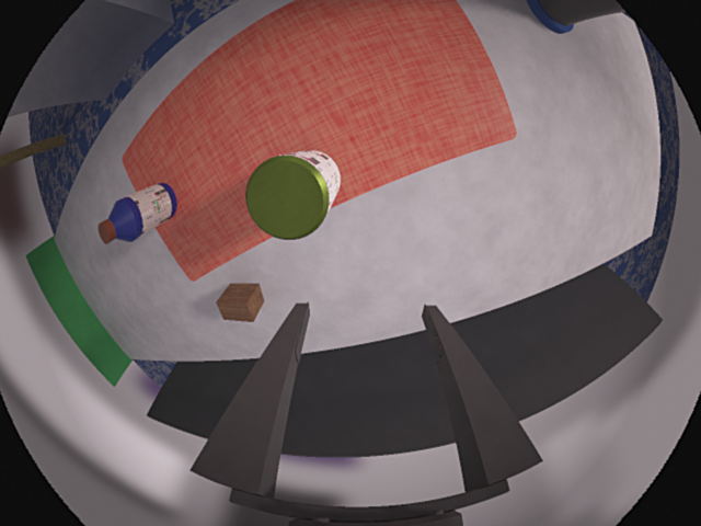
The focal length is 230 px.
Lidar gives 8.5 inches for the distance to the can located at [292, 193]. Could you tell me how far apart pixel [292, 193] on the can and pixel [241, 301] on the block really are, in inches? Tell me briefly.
Pixel [292, 193] on the can and pixel [241, 301] on the block are 10.4 inches apart.
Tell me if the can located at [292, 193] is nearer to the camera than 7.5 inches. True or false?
false
